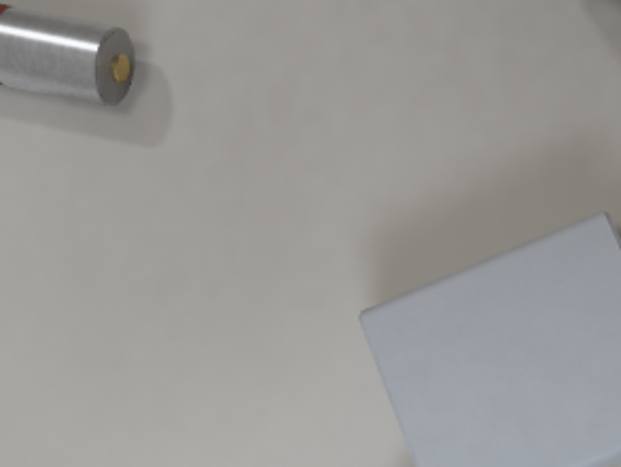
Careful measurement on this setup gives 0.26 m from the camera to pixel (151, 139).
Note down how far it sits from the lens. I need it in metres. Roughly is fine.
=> That's given as 0.26 m.
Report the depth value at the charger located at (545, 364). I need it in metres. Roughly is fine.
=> 0.21 m.
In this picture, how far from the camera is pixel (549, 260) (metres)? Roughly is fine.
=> 0.21 m.
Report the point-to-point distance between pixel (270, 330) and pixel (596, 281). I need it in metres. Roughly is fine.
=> 0.07 m
